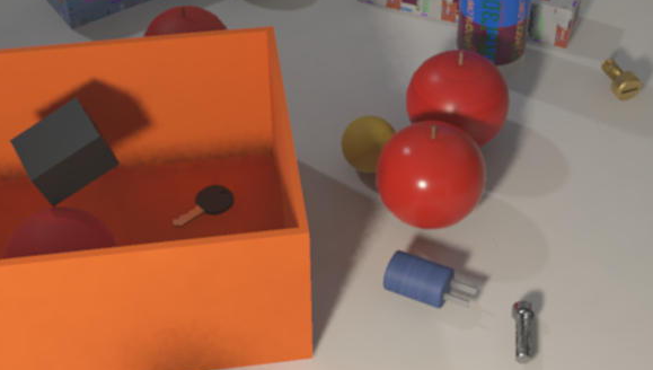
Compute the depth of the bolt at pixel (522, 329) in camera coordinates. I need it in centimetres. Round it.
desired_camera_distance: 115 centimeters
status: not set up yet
82 centimeters
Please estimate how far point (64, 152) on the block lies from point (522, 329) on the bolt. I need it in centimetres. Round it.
32 centimeters
